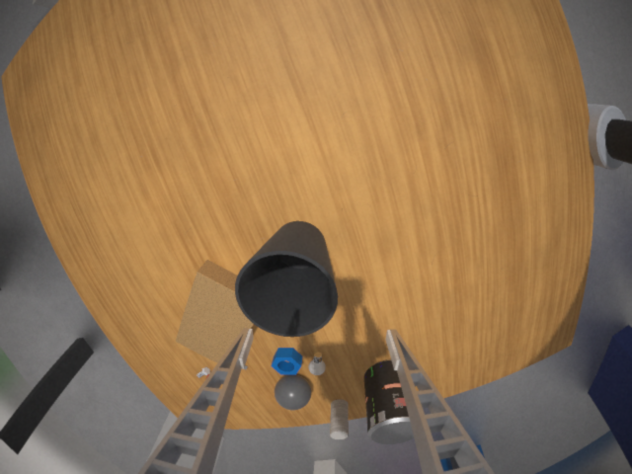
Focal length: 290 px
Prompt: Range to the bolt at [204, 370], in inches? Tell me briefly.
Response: Around 16.4 inches.

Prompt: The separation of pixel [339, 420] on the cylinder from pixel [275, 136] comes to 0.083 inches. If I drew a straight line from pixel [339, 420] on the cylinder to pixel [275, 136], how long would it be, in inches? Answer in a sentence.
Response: It looks closer to 16.4 inches, so I'd double-check that 0.083 inches.

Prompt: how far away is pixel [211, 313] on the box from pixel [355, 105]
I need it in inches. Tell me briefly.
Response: It's about 11.5 inches.

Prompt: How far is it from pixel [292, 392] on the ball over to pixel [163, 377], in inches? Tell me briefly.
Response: Just about 11 inches.

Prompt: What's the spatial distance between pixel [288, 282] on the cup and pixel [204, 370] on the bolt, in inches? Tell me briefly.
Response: It comes to 10 inches.

